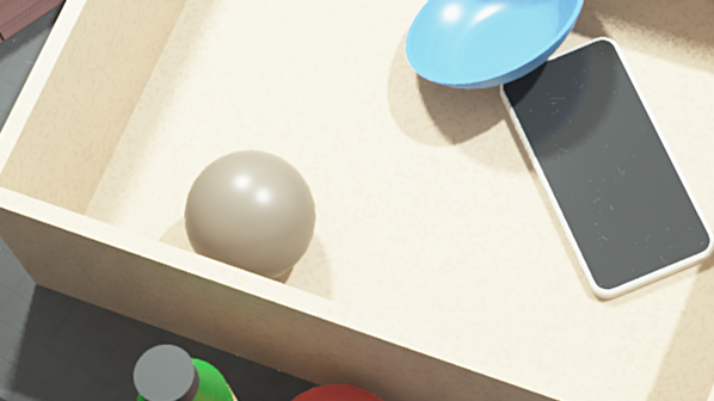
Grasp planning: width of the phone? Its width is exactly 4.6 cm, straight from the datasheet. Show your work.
Actual size = 4.6 cm, as given
No estimate is needed, so the answer is 4.6 cm.
